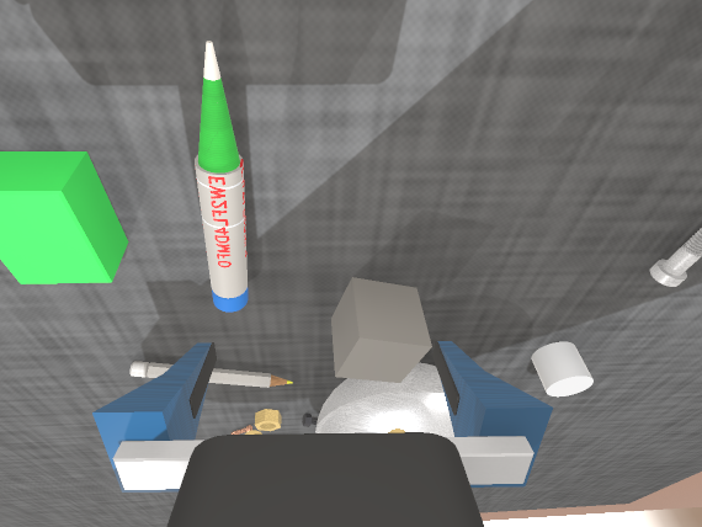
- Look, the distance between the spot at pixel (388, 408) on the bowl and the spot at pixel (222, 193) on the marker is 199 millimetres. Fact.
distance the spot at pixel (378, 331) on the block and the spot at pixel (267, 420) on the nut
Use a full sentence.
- In the real scene, the spot at pixel (378, 331) on the block and the spot at pixel (267, 420) on the nut are separated by 143 millimetres, point to point.
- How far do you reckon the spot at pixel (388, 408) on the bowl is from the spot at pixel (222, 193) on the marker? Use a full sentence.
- The distance from the spot at pixel (388, 408) on the bowl to the spot at pixel (222, 193) on the marker is 199 millimetres.
